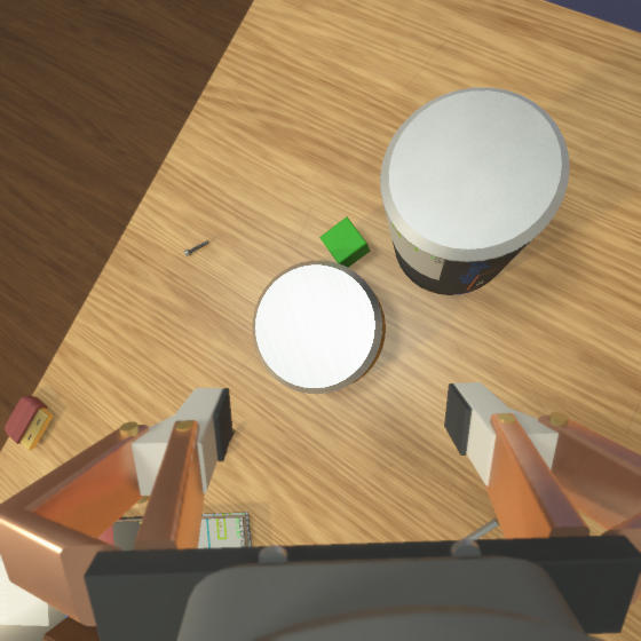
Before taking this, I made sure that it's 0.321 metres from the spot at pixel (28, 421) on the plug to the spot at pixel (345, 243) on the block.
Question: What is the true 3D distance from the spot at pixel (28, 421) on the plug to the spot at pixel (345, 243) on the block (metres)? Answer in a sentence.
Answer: It comes to 0.321 metres.

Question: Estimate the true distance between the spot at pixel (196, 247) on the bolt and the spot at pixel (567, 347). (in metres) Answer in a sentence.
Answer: I get 0.291 metres.

